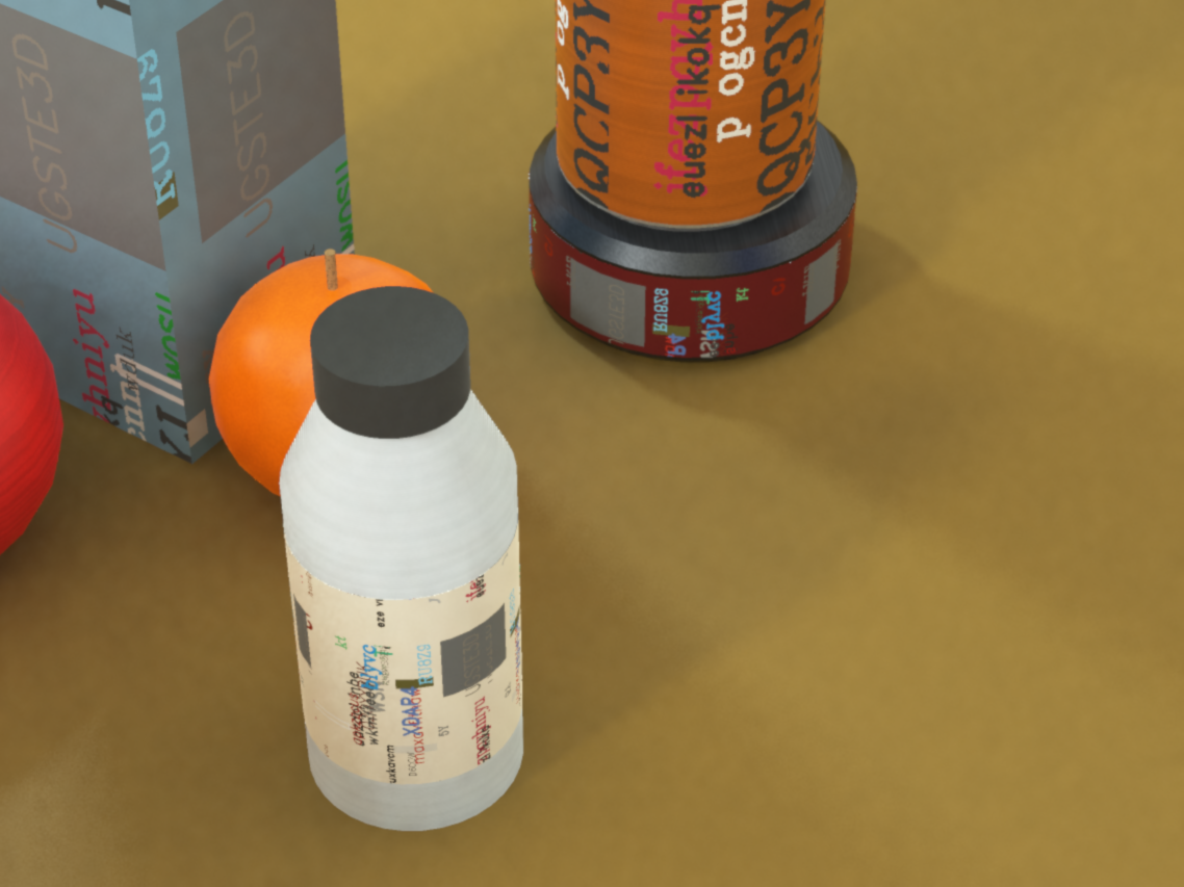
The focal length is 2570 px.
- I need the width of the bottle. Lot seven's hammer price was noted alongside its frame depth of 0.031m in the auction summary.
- That'd be about 0.046m.
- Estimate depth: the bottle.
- 0.492m, roughly.
